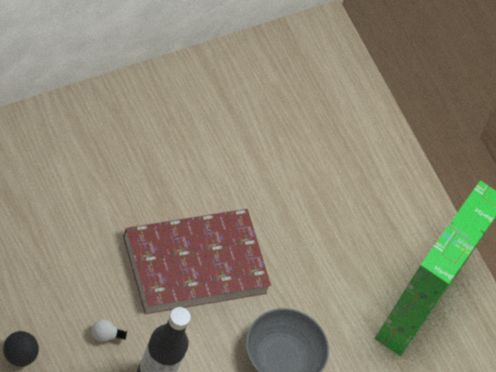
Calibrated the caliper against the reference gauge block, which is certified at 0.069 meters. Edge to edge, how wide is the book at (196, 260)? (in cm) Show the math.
Distance ≈ 363.4 cm
Edge pixels: (189, 217), (204, 303)
Apparent size = √((204 - 189)² + (303 - 217)²) = 87 px
Focal length ≈ 2240 px
Real size = distance · apparent size / focal length = 363.4 · 87 / 2240 = 14.1 cm
